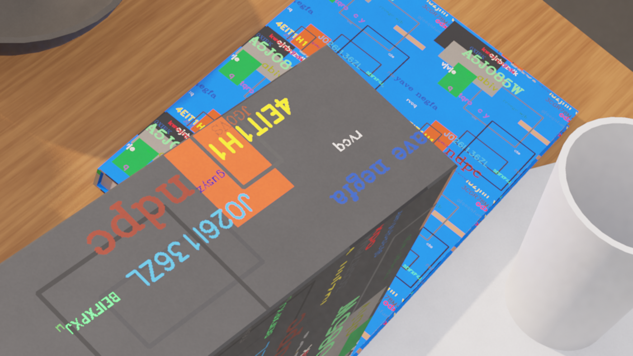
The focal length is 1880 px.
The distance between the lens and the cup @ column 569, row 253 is 77 cm.
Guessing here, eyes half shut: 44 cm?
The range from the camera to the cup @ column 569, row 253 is 77 cm.
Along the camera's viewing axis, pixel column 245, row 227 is 56 cm out.
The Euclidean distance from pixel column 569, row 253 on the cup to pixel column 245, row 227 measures 24 cm.
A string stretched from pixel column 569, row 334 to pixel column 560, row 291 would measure 3 cm.
